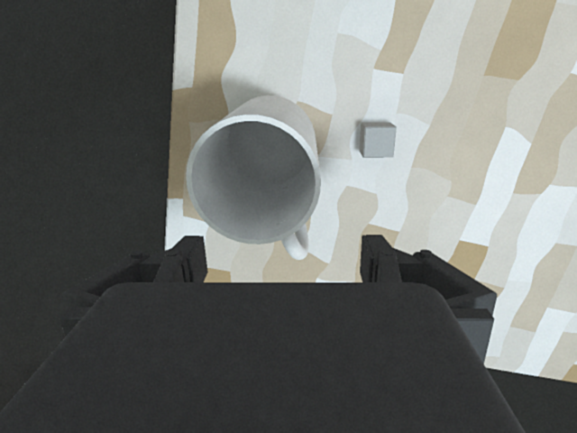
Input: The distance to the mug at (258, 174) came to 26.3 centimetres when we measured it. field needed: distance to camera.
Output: 26.3 centimetres
